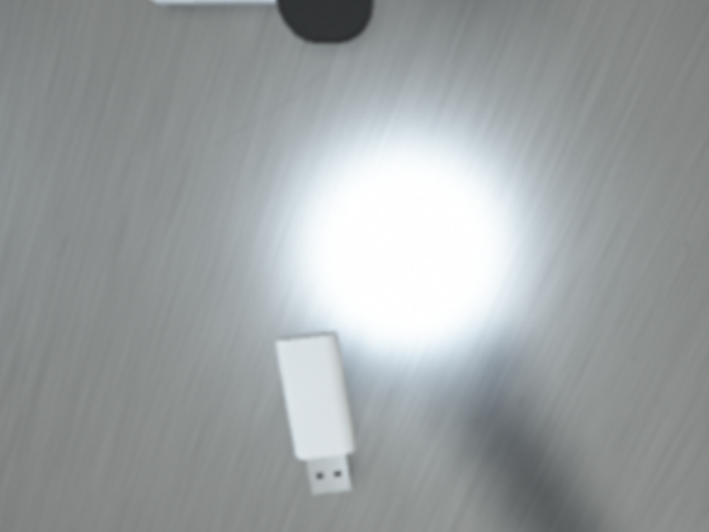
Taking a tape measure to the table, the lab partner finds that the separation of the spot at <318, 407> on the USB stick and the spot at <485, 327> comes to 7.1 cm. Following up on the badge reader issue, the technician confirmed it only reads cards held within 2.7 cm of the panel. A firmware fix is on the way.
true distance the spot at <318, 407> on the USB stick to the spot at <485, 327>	7.1 cm
